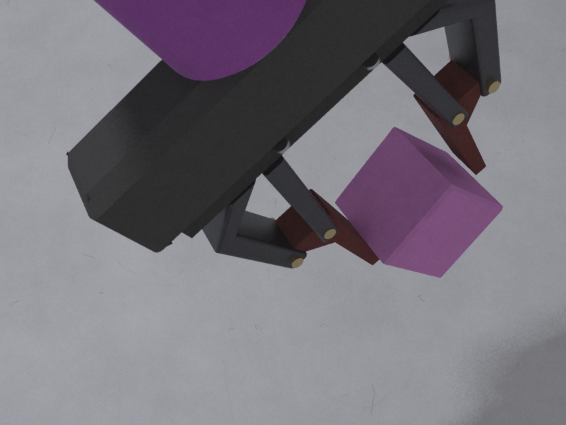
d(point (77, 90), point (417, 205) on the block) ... 35.5 cm
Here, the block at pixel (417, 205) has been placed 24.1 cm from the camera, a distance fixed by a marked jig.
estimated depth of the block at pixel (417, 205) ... 24.1 cm
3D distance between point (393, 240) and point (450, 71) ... 6.2 cm
